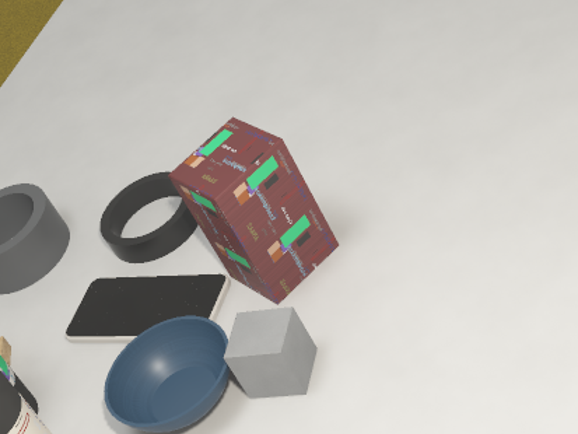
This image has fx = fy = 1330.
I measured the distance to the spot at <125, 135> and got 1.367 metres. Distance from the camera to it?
1.367 metres

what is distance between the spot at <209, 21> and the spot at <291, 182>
0.456 metres

